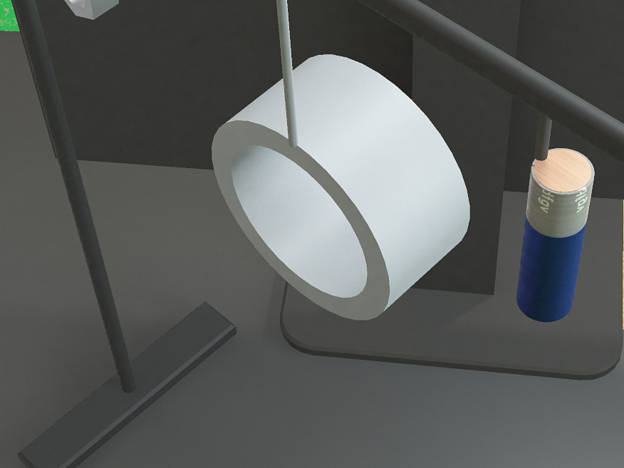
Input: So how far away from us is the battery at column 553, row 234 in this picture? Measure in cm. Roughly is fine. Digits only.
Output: 43
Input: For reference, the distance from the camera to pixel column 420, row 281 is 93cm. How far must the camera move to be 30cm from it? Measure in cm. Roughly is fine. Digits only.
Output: 63
